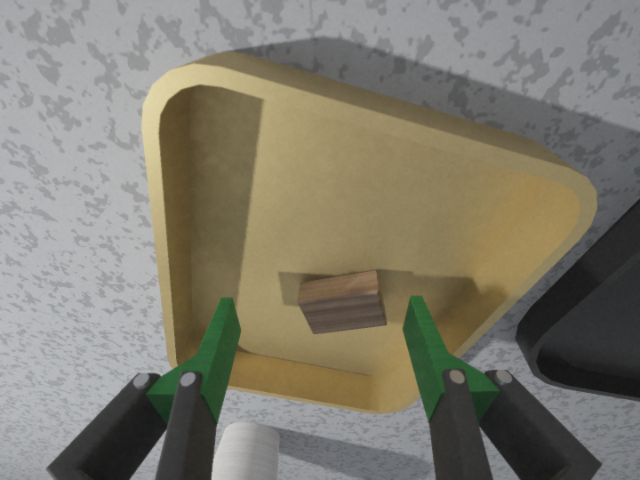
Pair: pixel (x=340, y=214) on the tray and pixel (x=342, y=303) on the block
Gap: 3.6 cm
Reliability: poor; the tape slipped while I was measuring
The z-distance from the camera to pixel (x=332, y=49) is 9 cm.
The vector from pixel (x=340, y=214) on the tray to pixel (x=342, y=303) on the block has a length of 4 cm.
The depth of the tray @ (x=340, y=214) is 12.2 cm.
